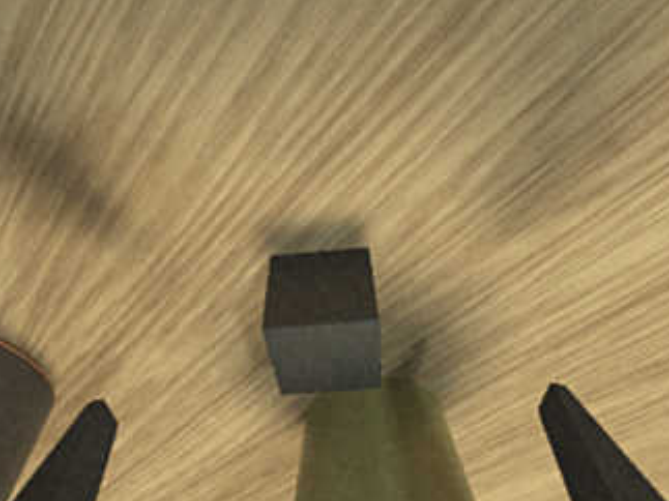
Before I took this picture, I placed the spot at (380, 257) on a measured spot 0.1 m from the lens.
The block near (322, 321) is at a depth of 0.082 m.
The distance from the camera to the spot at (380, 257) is 0.1 m.
